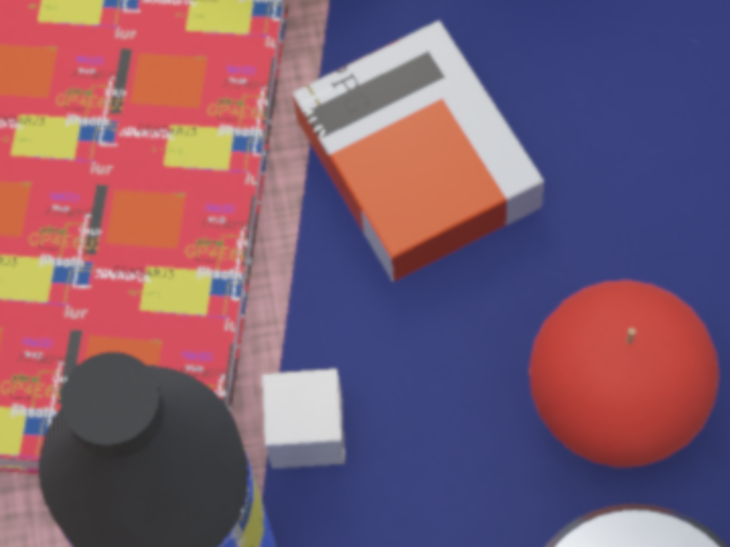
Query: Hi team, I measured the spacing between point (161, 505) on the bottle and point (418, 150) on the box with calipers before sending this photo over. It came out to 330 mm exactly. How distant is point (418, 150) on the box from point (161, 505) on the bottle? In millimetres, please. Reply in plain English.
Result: The direct distance between point (161, 505) on the bottle and point (418, 150) on the box works out to 330 mm.
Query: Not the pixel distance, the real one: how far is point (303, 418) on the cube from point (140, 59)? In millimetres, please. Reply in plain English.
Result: Measured in 3D, the distance from point (303, 418) on the cube to point (140, 59) is 249 mm.
